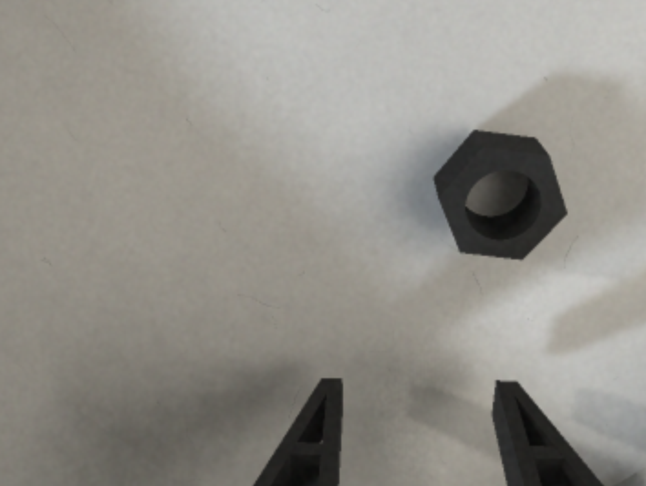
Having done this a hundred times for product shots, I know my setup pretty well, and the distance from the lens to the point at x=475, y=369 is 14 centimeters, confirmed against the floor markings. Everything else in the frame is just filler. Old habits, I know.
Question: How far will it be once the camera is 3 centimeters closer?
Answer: 11 centimeters

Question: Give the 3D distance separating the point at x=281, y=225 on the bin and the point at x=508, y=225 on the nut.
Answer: 4.2 centimeters

